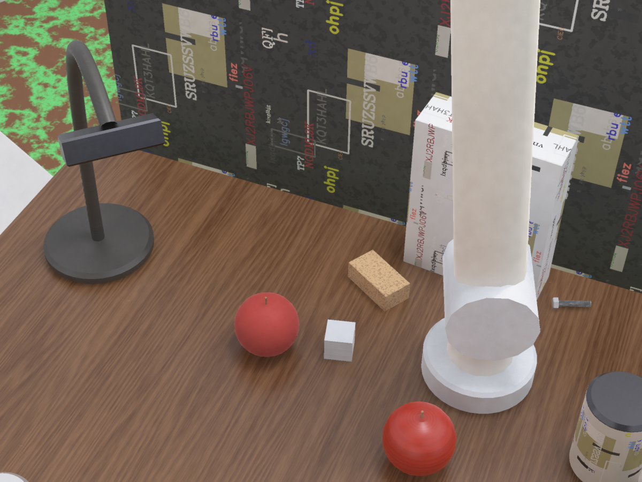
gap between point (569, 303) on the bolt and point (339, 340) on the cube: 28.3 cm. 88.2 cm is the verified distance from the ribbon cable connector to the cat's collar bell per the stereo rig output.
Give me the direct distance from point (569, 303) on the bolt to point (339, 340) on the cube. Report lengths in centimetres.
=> 28.3 cm.
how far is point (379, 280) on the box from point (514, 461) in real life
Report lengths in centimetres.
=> 27.1 cm.
